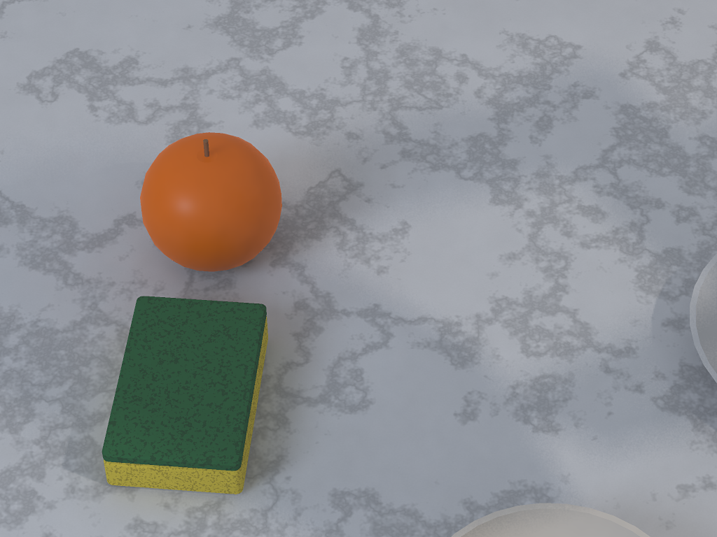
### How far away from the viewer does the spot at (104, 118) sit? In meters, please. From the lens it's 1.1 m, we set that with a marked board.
It's 1.1 metres away.

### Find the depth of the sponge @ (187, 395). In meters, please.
The camera is 0.933 metres from the sponge @ (187, 395).

